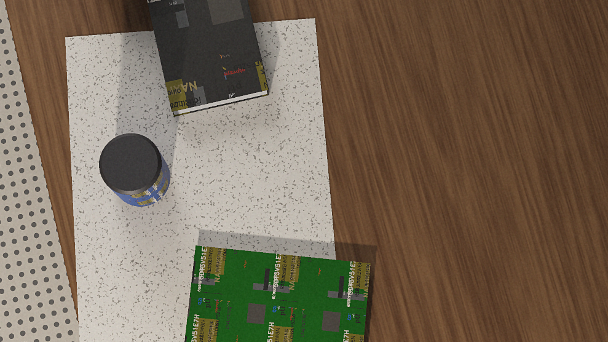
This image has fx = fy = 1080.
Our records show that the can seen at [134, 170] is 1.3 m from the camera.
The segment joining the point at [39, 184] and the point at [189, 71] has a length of 0.77 m.
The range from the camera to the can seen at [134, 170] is 1.3 m.
